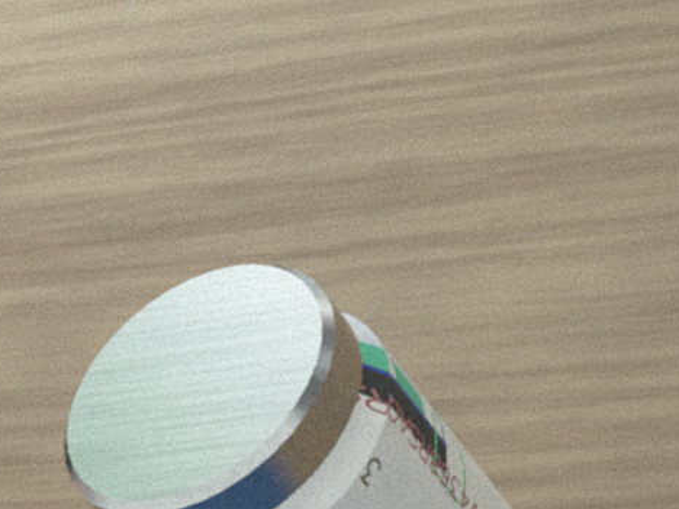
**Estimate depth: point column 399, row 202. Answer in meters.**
0.886

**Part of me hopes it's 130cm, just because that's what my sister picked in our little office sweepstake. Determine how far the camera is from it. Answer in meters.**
0.886

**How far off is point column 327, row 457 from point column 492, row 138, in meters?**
0.272

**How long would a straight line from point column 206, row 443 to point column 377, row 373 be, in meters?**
0.04

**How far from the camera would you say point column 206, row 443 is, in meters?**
0.624

